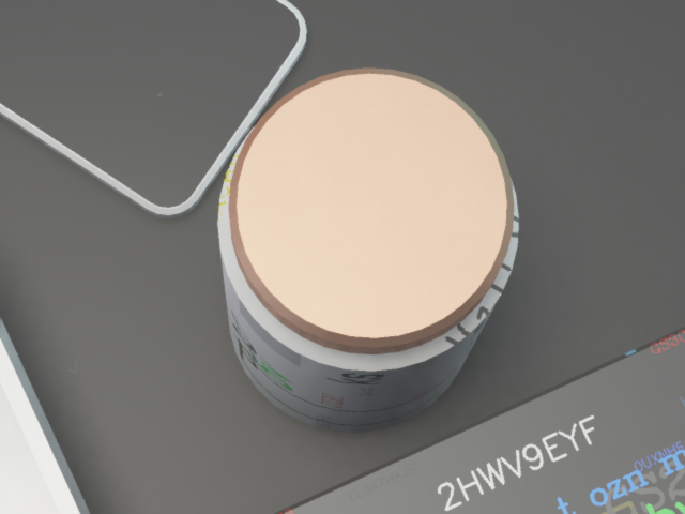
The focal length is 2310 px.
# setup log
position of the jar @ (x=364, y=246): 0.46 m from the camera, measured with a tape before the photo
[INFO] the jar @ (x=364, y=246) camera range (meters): 0.46
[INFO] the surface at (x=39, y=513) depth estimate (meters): 0.57
